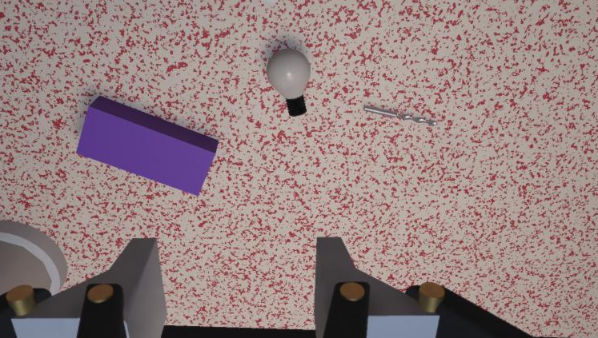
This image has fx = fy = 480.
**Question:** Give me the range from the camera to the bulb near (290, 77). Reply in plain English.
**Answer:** Seen from the camera, the bulb near (290, 77) lies at a depth of 0.326 metres.

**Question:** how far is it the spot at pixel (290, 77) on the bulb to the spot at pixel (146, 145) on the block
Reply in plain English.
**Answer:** From the spot at pixel (290, 77) on the bulb to the spot at pixel (146, 145) on the block it is 0.117 metres.

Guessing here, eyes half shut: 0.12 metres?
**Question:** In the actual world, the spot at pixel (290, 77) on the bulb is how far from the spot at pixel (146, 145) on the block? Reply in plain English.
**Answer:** A string stretched from the spot at pixel (290, 77) on the bulb to the spot at pixel (146, 145) on the block would measure 0.117 metres.

